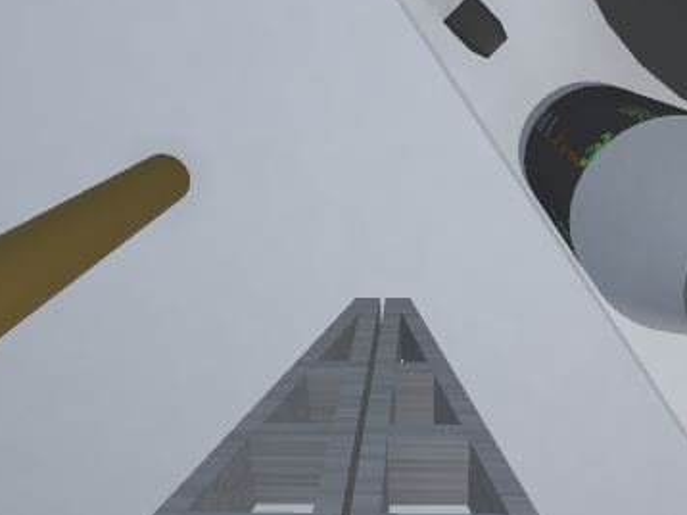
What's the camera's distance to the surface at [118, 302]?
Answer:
123.2 cm.
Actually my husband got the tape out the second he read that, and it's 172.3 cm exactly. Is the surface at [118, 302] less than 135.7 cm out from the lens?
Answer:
No.
